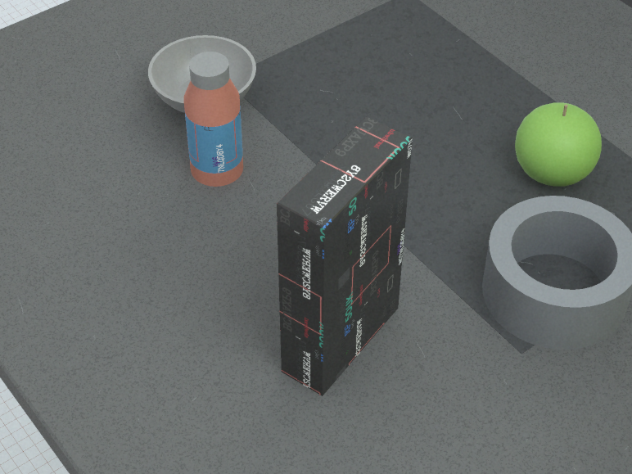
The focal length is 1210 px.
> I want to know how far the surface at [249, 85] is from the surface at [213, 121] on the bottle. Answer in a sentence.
From the surface at [213, 121] on the bottle to the surface at [249, 85] it is 10 centimeters.
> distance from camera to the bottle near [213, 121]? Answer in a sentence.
The depth of the bottle near [213, 121] is 93 centimeters.
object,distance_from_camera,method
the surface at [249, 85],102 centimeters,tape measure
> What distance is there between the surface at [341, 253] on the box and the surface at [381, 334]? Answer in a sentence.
A straight line from the surface at [341, 253] on the box to the surface at [381, 334] would be 14 centimeters long.
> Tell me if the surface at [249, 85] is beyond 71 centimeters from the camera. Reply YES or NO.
YES.
